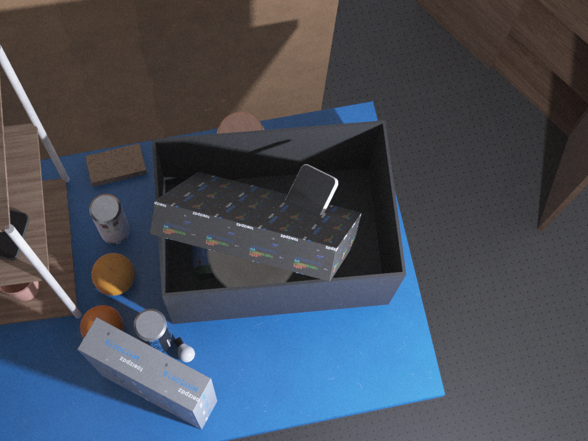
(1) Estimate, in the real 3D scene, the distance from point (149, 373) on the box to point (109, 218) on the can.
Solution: 0.32 meters
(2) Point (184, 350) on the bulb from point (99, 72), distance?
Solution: 0.77 meters
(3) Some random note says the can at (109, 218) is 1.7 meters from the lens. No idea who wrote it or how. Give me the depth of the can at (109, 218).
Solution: 1.71 meters
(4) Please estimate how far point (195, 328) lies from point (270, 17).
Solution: 0.72 meters
